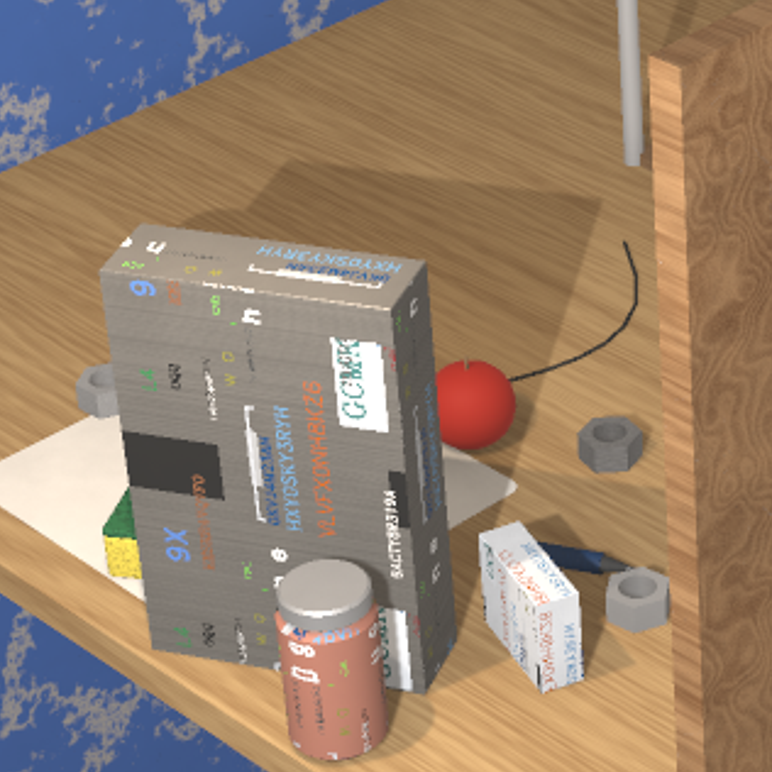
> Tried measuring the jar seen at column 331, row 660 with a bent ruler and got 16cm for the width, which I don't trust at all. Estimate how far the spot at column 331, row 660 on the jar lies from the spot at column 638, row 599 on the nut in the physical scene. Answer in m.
Straight line: 0.23 meters.
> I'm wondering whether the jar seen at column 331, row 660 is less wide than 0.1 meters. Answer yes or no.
yes
